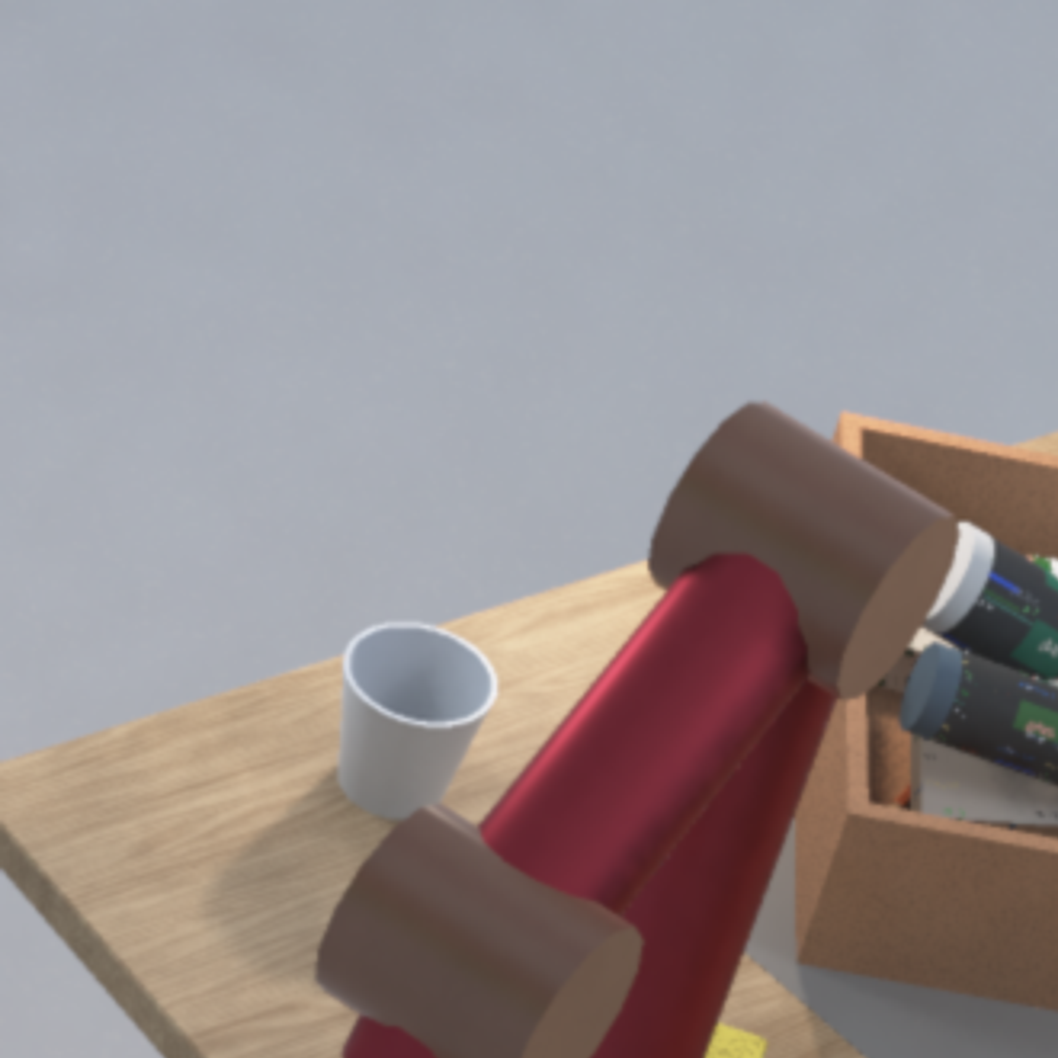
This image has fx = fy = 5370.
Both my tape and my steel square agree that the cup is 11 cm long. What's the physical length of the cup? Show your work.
Actual span = 11.0 cm (from the question)
So the length is 11.0 cm.
